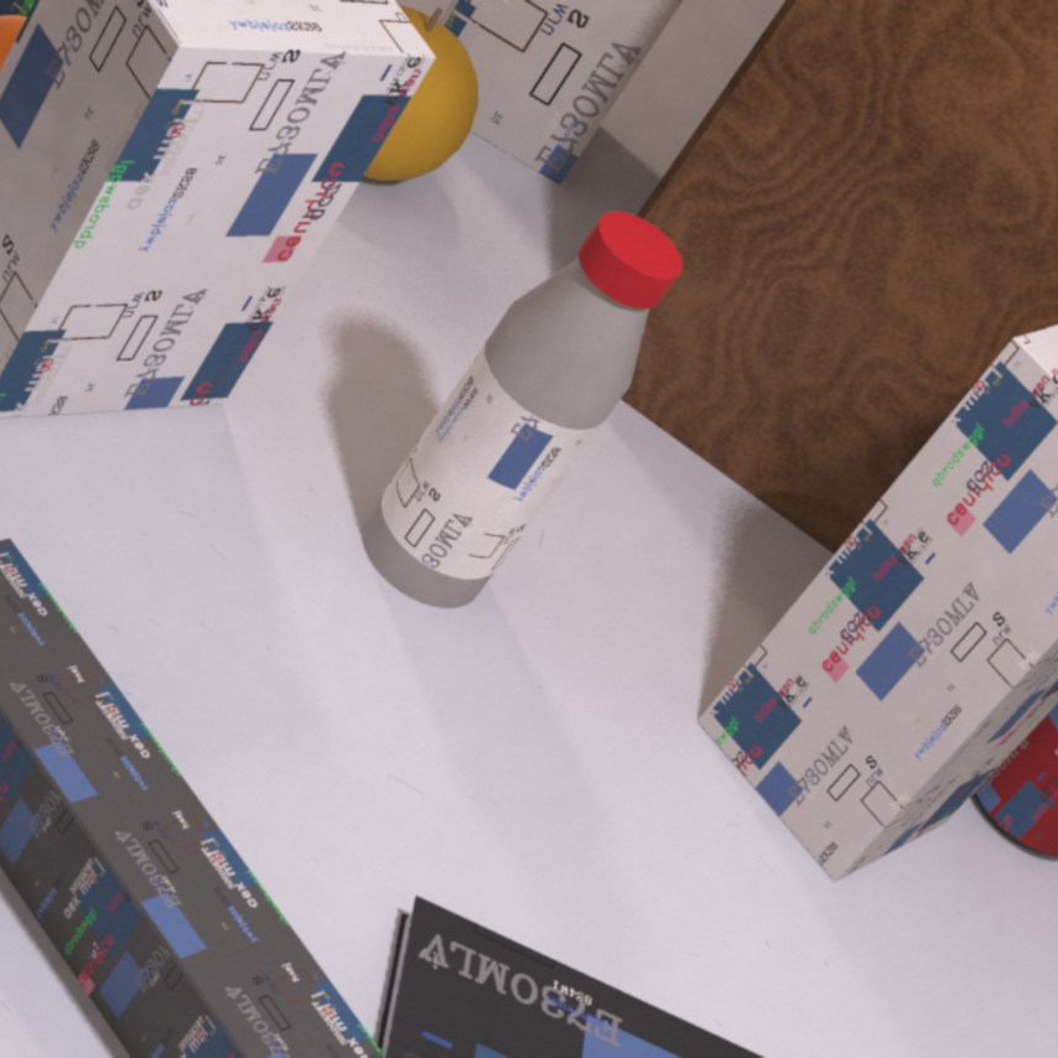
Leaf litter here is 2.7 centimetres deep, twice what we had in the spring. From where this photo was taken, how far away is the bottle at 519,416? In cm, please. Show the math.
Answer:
Actual size ≈ 4.5 cm
Opposite edges: (468, 368), (583, 447)
Size in pixels = √((583 − 468)² + (447 − 368)²) = 140 px
Focal length ≈ 2900 px
Distance = focal length × actual size ÷ size in pixels = 2900 × 4.5 ÷ 140 = 93.2 cm
